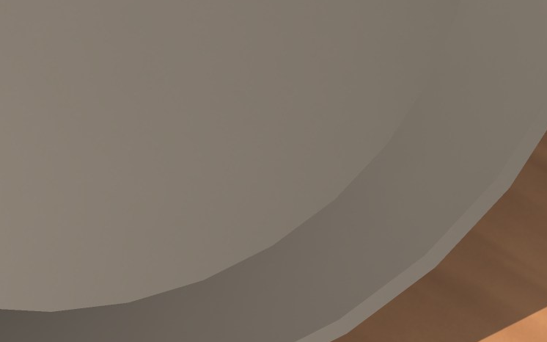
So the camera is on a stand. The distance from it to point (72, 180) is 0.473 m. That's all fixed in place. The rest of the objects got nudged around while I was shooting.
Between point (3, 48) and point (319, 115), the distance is 0.073 m.
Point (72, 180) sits 0.473 m from the camera.
